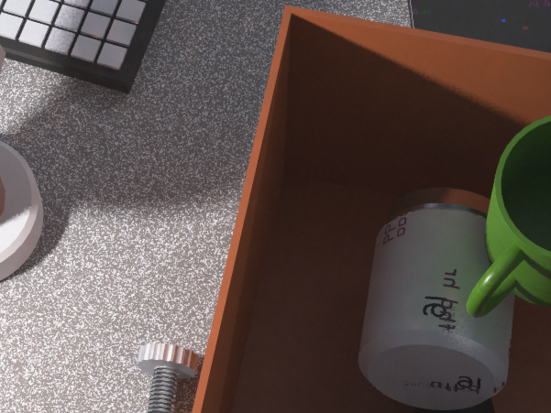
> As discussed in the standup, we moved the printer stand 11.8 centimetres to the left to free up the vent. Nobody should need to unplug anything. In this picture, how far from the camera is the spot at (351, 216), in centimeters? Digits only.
109
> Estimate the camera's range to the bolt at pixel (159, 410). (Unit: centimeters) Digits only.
101.3
